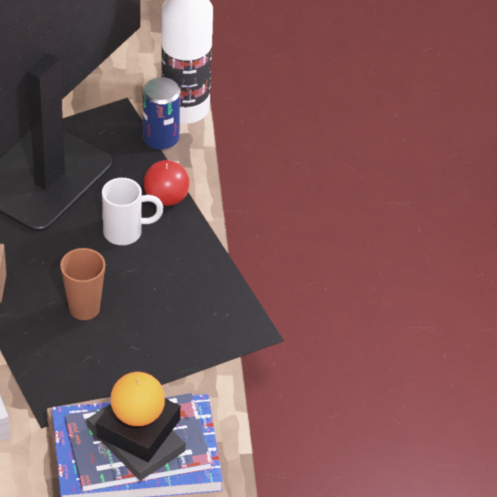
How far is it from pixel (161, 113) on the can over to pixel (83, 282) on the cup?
Around 1.4 ft.
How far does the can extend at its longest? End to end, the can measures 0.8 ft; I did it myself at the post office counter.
0.8 ft.
